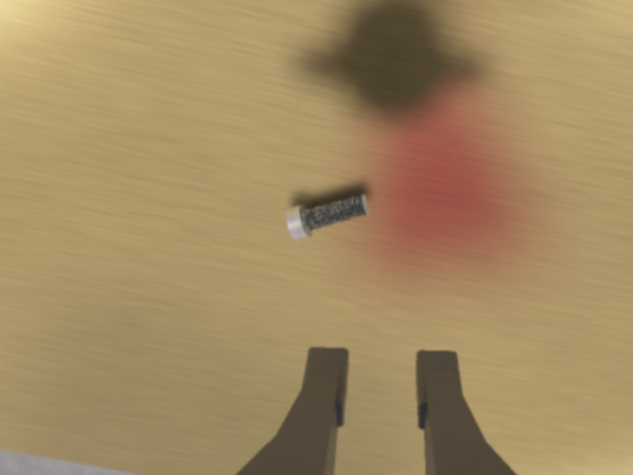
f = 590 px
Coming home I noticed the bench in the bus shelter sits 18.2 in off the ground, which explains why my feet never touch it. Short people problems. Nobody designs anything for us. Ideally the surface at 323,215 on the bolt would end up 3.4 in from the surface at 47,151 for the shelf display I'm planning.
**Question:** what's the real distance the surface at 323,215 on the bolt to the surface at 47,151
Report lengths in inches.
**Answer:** 4

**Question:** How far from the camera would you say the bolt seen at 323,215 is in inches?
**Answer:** 8.4

